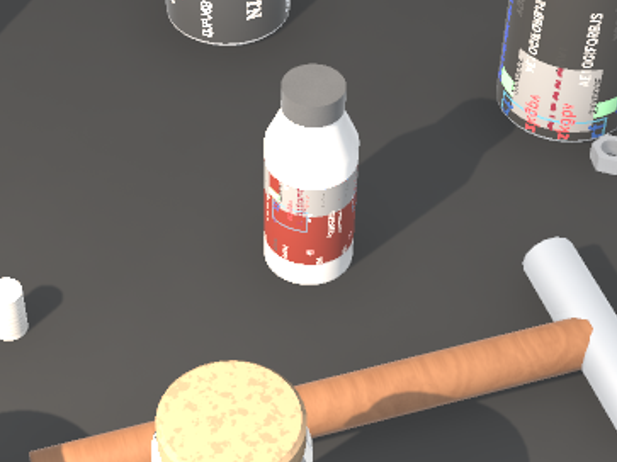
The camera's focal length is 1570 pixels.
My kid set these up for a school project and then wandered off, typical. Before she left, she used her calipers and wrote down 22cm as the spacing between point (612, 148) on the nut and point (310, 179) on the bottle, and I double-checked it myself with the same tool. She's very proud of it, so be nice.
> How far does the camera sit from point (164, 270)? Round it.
It's 86cm away.
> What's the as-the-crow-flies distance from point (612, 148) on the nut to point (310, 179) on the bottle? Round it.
I get 22cm.
